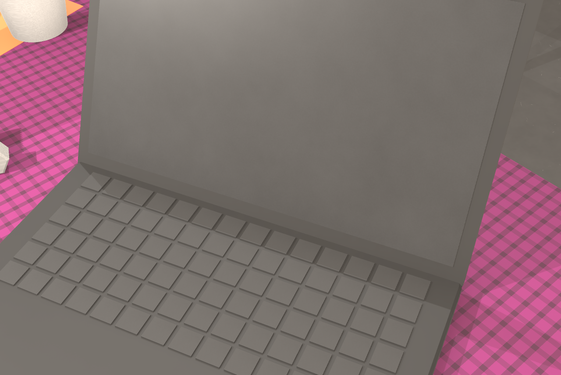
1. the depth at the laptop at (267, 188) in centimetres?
49.4
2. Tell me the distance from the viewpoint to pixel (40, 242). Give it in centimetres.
49.2
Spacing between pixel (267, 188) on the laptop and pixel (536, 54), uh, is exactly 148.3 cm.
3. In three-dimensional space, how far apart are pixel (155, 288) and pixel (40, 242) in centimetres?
9.5
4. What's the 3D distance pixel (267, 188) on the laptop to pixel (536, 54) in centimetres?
148.3
